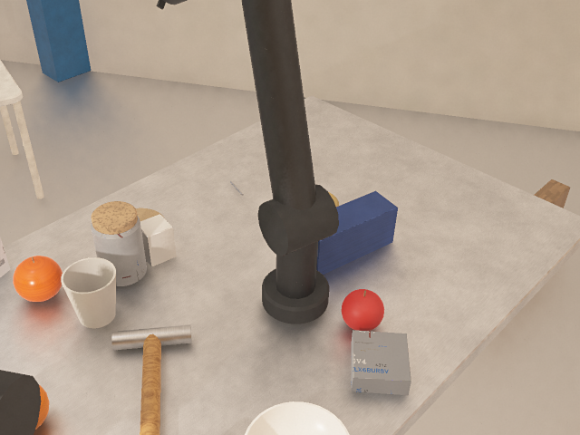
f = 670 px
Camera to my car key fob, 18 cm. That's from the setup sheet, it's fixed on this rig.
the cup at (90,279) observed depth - 100.3 cm.
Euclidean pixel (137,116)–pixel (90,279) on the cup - 234.3 cm.
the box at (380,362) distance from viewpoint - 90.9 cm.
